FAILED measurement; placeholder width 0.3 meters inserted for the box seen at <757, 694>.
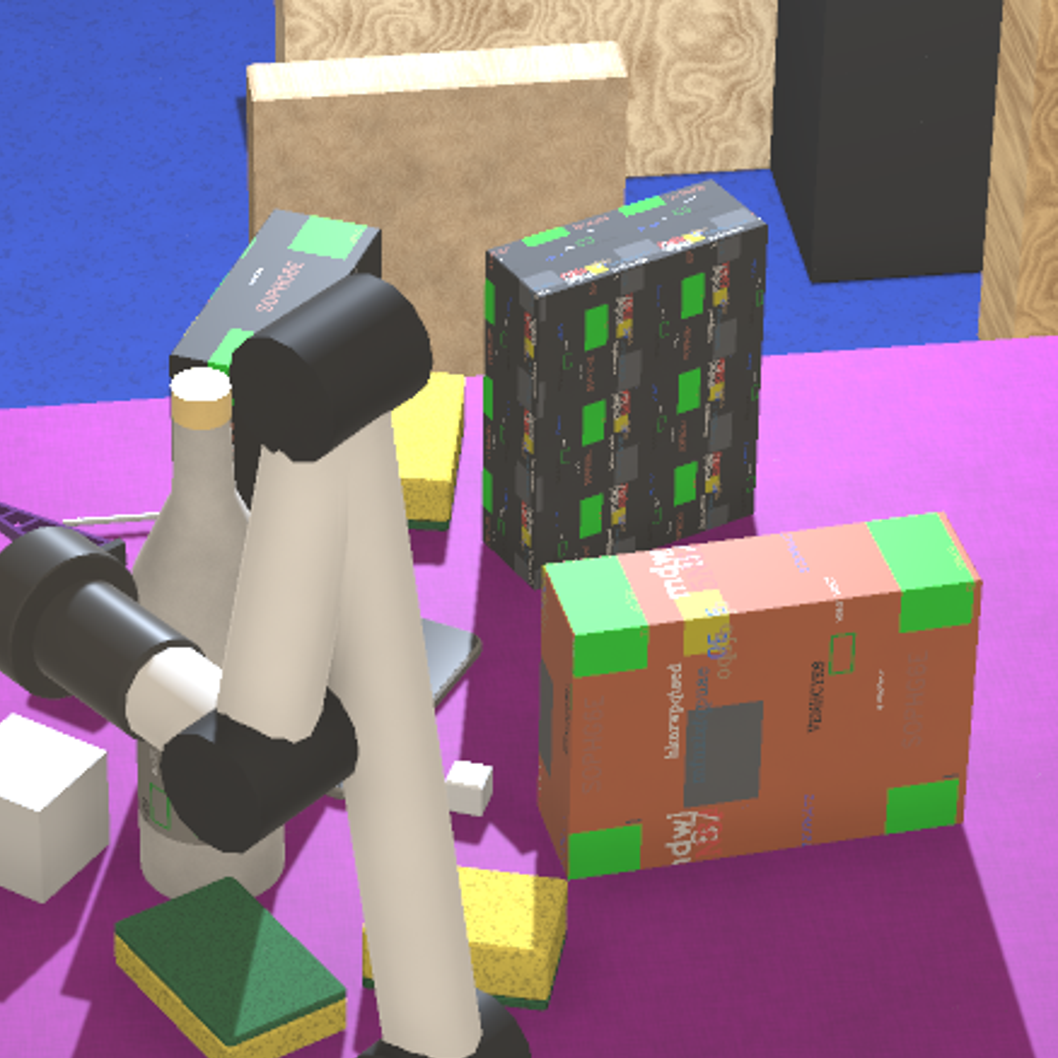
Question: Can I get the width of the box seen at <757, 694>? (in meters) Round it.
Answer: 0.2 meters, roughly.

